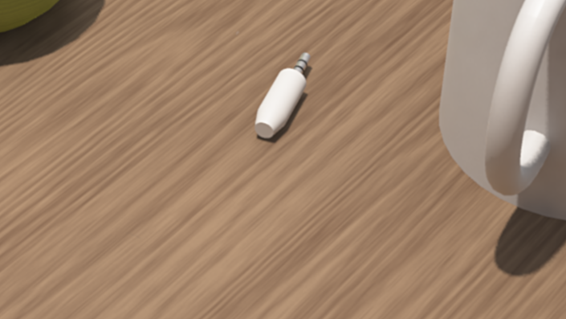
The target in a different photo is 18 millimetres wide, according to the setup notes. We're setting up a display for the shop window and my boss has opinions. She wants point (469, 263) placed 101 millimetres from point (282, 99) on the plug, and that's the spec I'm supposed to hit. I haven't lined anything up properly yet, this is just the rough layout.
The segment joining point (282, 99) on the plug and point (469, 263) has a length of 84 millimetres.
